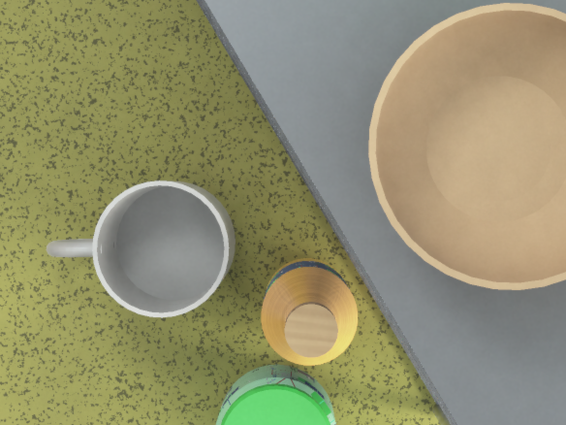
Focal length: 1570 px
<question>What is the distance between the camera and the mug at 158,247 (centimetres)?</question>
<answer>110.8</answer>
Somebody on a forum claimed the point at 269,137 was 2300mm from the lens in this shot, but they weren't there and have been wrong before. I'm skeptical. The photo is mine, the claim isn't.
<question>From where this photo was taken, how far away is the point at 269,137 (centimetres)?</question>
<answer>111</answer>
